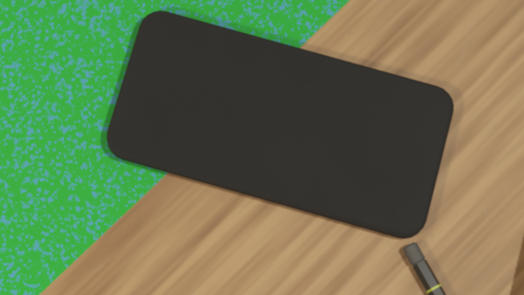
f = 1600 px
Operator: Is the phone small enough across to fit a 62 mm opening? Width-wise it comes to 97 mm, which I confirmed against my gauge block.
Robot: No.
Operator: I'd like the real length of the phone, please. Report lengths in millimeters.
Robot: Approx. 199 mm.
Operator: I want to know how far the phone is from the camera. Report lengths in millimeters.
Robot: Approx. 974 mm.
